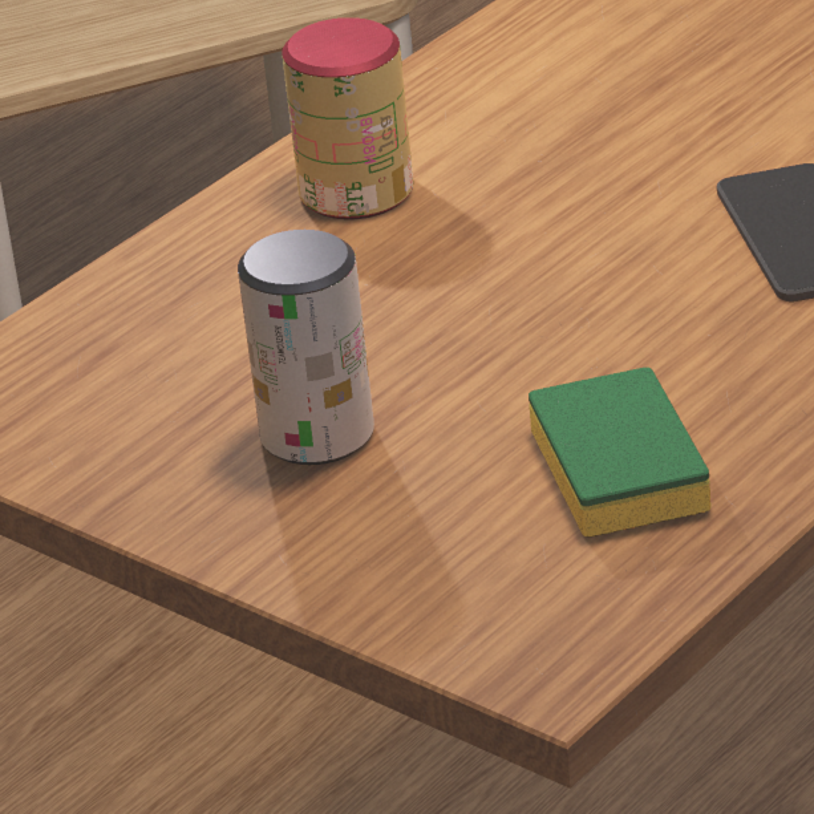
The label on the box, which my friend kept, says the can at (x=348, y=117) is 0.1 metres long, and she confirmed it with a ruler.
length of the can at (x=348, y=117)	0.1 metres.
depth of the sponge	1.5 metres.
